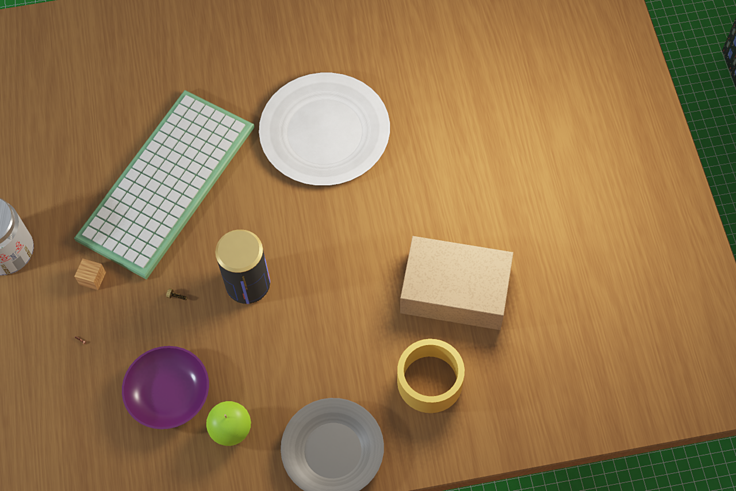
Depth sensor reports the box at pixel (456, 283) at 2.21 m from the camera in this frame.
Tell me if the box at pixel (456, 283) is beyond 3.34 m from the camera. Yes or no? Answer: No.
